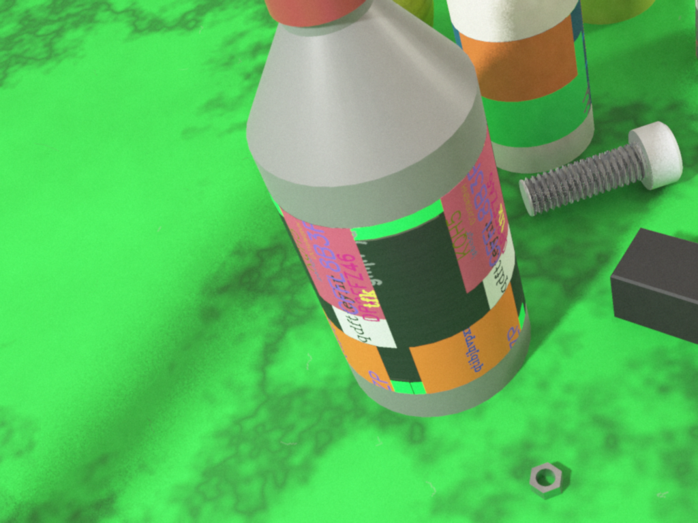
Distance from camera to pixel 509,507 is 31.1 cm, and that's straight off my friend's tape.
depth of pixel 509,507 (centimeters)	31.1
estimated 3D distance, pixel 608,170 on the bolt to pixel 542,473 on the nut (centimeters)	12.7
